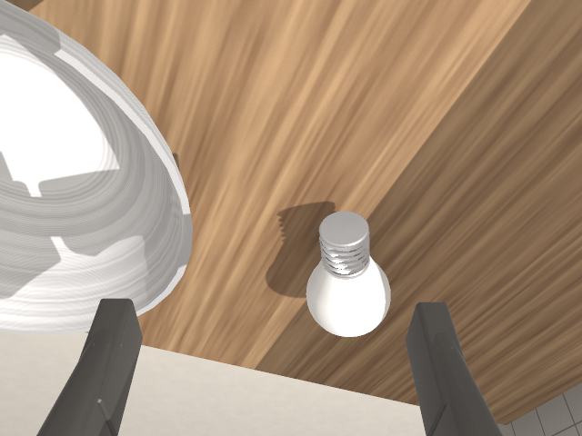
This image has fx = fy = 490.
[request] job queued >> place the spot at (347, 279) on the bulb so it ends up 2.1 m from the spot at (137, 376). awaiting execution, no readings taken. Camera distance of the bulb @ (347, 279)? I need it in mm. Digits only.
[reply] 258
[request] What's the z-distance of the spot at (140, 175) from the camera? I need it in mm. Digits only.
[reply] 240
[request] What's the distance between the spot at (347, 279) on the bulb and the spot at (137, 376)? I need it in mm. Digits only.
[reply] 2223
